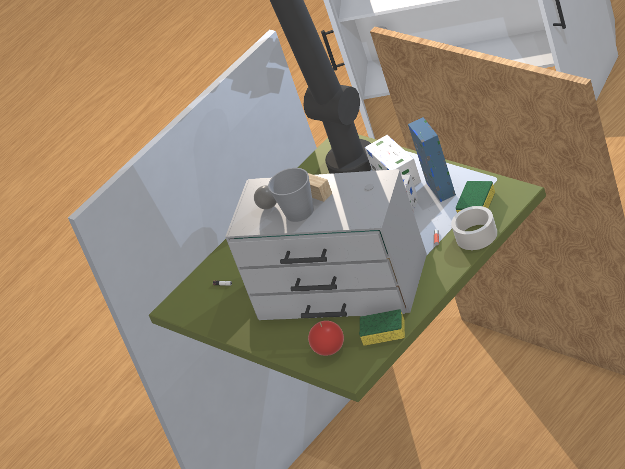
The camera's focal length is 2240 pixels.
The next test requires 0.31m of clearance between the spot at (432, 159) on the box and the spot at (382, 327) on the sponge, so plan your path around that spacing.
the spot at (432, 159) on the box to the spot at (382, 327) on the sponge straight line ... 0.46m.
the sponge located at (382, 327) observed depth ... 4.83m.
